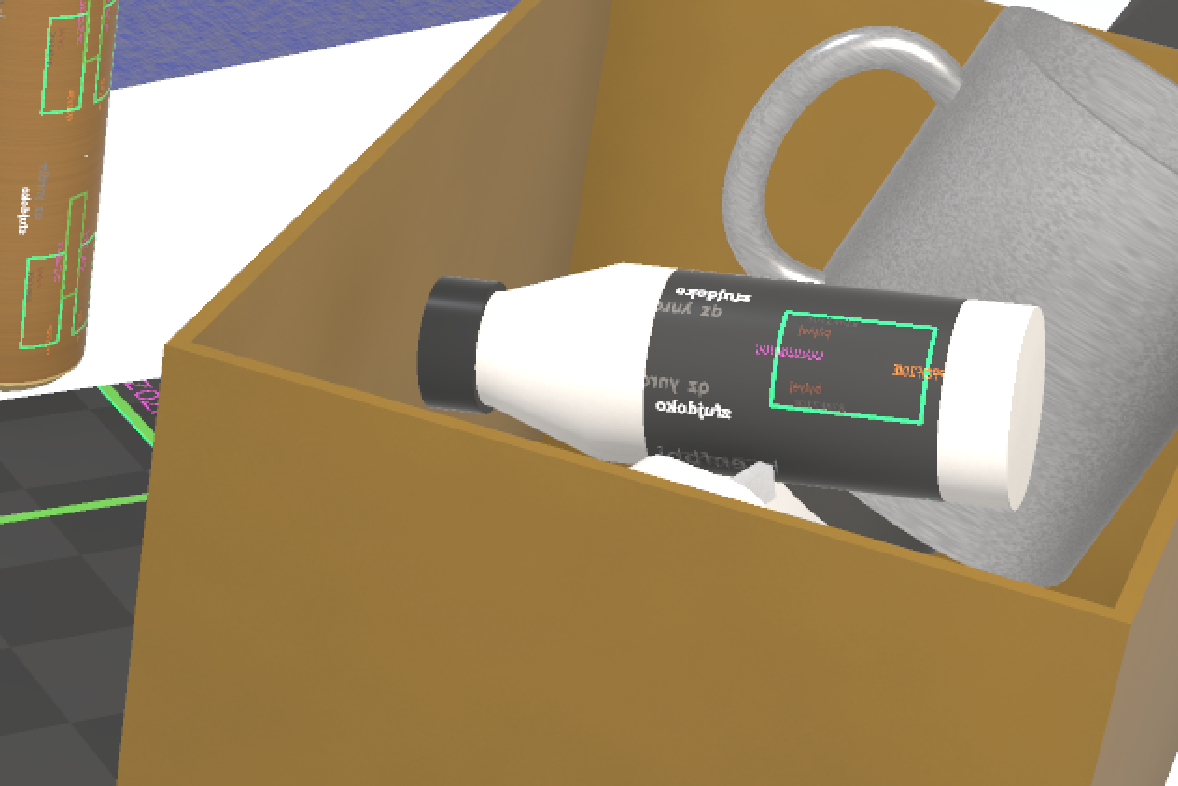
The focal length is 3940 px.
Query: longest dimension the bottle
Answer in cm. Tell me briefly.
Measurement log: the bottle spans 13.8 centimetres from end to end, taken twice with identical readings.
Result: 13.8 centimetres, as you mentioned.
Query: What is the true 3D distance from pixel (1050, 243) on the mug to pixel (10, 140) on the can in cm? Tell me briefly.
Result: Straight line: 32.7 centimetres.
